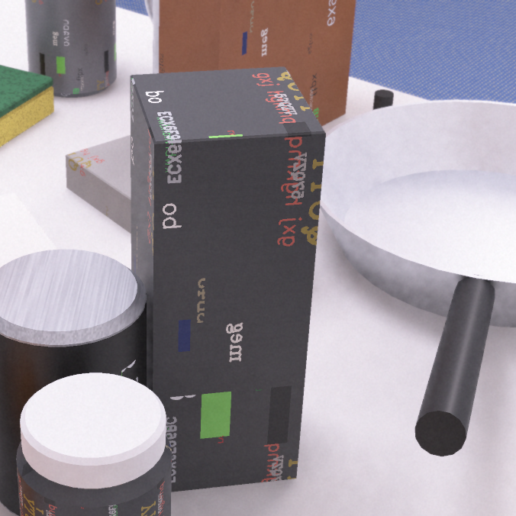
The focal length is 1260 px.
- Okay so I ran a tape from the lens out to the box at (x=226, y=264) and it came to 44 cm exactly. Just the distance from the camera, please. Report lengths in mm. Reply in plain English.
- The answer is 440 millimetres.
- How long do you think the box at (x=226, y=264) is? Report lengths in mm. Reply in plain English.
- 161 millimetres end to end.
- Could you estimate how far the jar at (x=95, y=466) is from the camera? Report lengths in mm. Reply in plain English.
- The depth is 376 millimetres.
